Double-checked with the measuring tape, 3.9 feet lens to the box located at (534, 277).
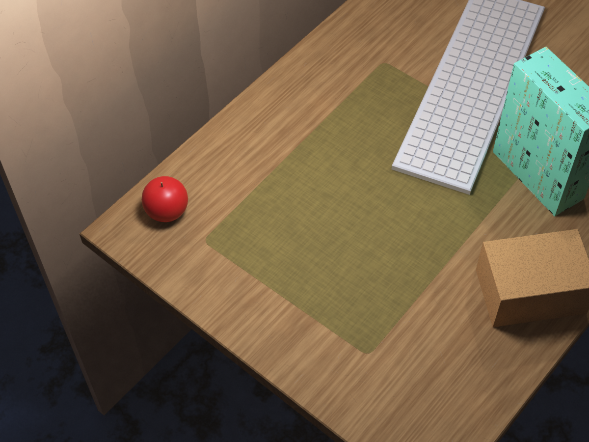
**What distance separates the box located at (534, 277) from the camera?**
3.9 feet

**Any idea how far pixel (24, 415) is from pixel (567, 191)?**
~3.8 feet

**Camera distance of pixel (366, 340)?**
~4 feet

